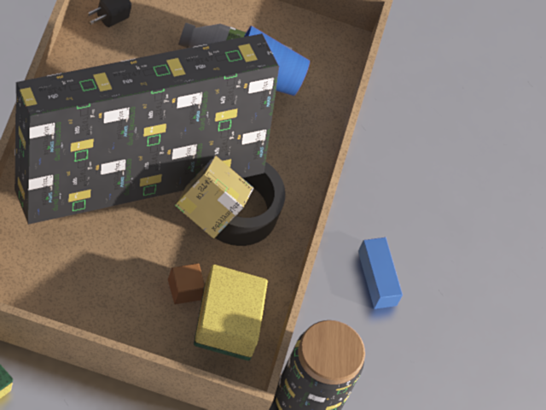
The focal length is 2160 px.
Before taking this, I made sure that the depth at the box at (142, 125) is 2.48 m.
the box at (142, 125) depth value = 2.48 m.
